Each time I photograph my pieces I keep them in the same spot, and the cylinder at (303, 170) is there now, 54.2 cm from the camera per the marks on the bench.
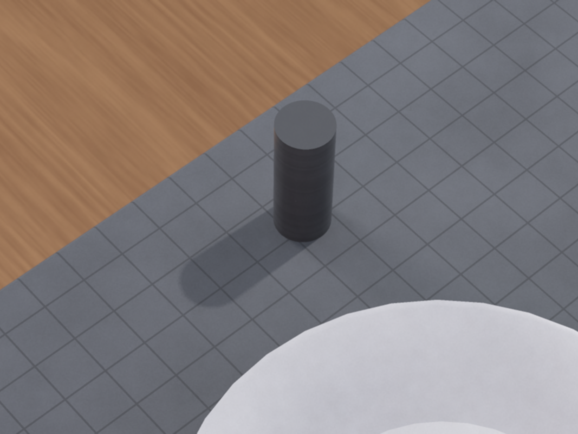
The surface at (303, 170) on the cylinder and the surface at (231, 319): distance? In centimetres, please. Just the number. 5.3
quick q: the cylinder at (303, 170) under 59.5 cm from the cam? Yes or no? yes
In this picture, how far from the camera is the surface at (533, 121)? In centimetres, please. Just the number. 60.4
